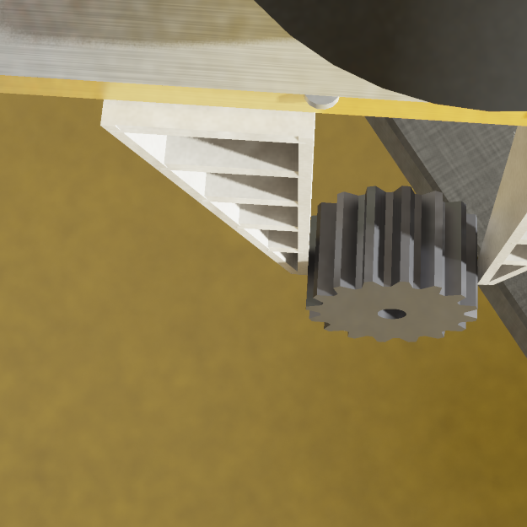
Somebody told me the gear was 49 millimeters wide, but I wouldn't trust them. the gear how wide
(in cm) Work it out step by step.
Distance from the camera: about 22.8 cm
Edges: (309, 263), (476, 263)
Size in the image = 476 - 309 = 167 px
Focal length: about 1110 px
True size = distance from the camera * size in the image / focal length = 22.8 * 167 / 1110 = 3.4 cm
